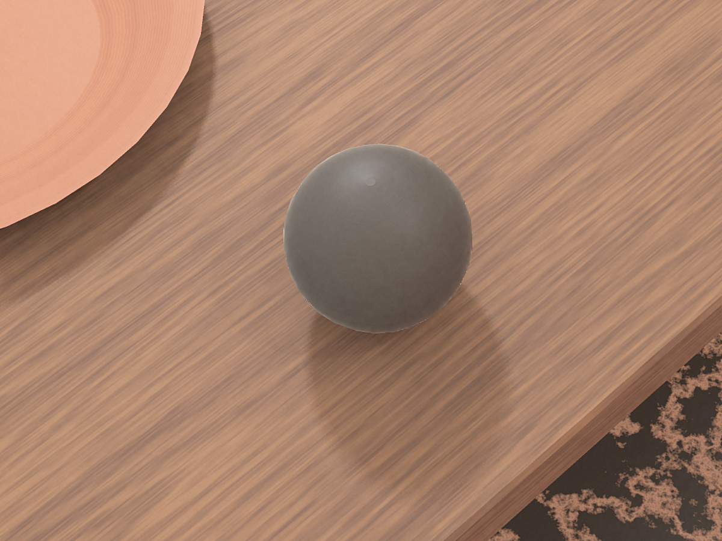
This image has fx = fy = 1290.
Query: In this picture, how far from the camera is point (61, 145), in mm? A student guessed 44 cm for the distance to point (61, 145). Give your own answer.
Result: 521 mm.
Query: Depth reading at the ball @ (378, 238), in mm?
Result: 420 mm.
